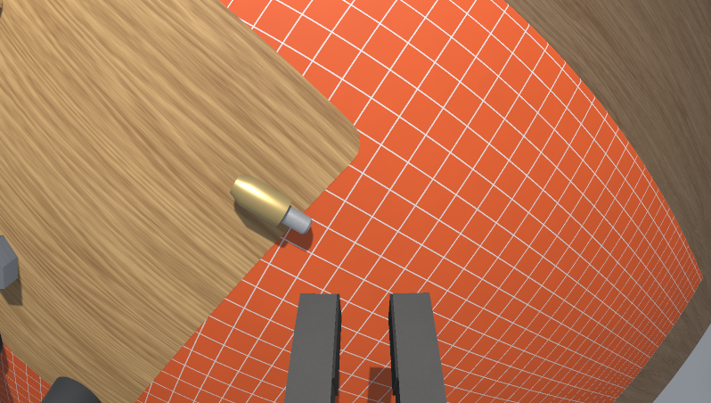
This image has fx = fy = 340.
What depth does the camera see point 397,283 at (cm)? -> 19 centimetres
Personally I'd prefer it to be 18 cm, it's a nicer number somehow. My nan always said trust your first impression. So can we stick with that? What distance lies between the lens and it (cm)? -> 19 centimetres
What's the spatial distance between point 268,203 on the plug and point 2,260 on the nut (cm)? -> 19.4 centimetres
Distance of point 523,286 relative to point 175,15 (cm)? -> 25.6 centimetres
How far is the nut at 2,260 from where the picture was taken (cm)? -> 13.6 centimetres
